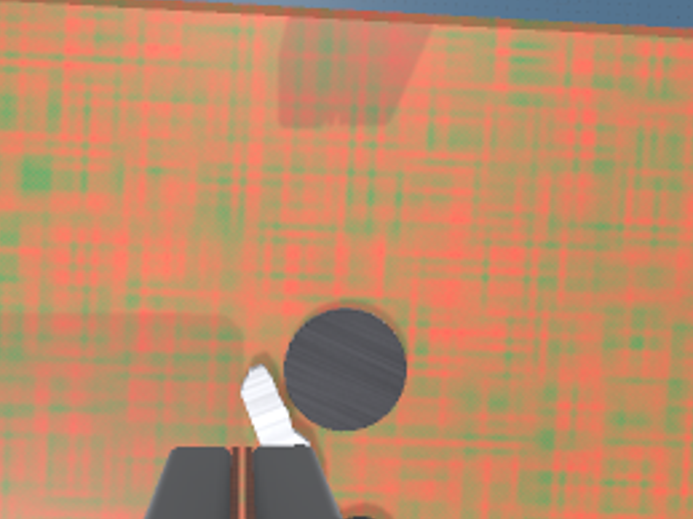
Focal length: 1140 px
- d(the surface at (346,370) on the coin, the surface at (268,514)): 85mm
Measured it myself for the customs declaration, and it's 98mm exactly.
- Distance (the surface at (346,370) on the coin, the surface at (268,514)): 98mm
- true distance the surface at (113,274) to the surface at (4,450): 45mm
